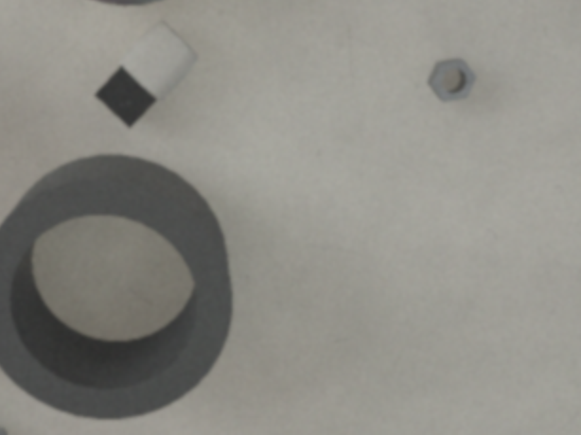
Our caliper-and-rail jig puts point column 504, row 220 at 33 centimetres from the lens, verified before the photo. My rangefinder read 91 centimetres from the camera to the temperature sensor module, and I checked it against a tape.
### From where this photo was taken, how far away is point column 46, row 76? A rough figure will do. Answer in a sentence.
In camera coordinates, point column 46, row 76 has a depth of 29 centimetres.

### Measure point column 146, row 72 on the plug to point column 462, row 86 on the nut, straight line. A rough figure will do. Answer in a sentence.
Between point column 146, row 72 on the plug and point column 462, row 86 on the nut, the distance is 12 centimetres.

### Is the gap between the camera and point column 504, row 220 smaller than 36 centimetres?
Yes

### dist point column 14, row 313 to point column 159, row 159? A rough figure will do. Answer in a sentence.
Taking depth into account, point column 14, row 313 and point column 159, row 159 are 8 centimetres apart.

